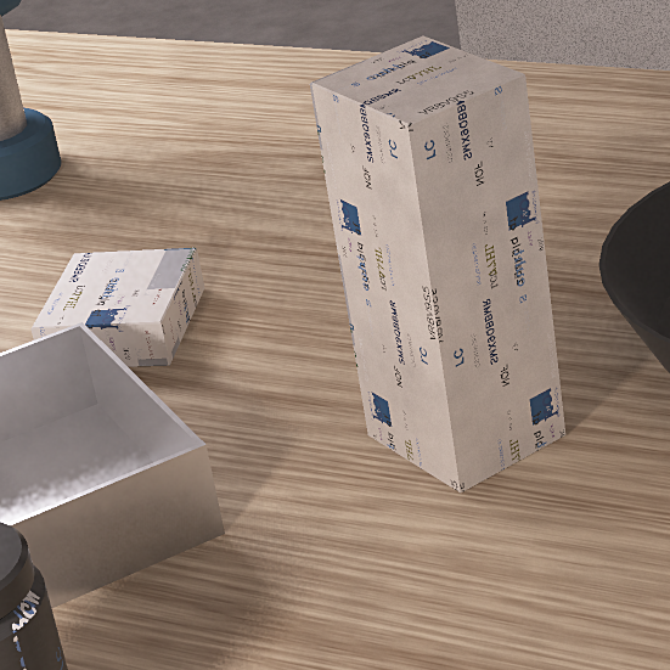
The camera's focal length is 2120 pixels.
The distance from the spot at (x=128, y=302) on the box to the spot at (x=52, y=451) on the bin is 4.4 inches.
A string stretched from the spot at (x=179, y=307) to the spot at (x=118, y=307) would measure 1.3 inches.
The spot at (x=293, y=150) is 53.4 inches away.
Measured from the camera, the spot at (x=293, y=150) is 53.4 inches away.
